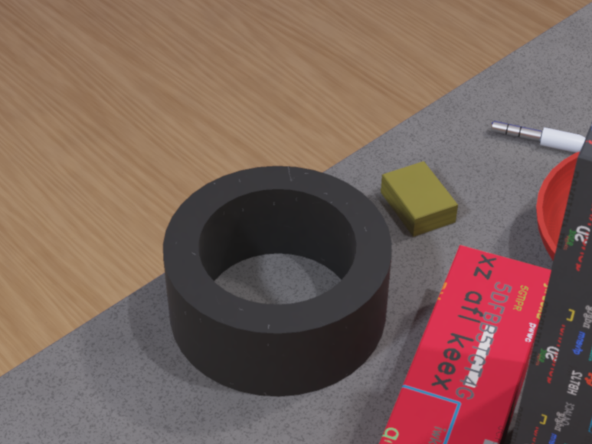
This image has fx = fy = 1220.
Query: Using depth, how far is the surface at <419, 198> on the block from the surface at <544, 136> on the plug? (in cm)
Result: Around 9.6 cm.
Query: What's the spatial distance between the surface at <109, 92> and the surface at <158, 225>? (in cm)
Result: Around 34.2 cm.
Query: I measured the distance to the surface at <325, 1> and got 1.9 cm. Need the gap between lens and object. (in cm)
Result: About 232.5 cm, going by the photo. Is 1.9 cm a typo?
